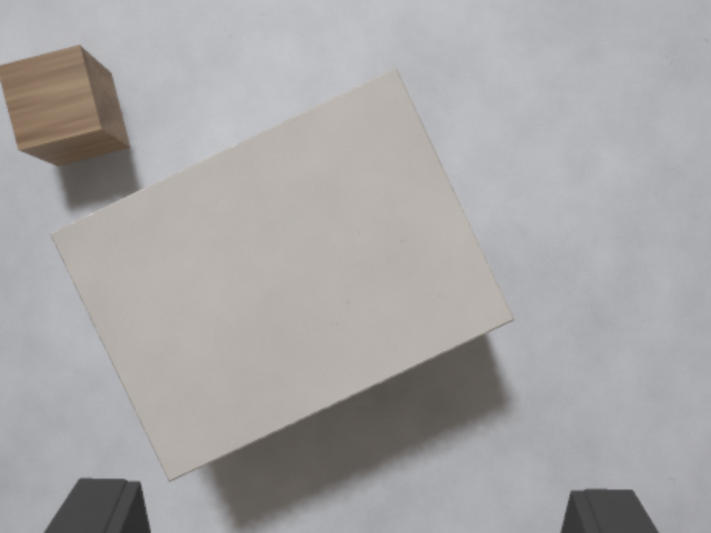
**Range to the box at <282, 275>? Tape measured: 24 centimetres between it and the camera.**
The depth at the box at <282, 275> is 24 centimetres.

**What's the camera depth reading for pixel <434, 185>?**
Along the camera's viewing axis, pixel <434, 185> is 24.1 centimetres out.

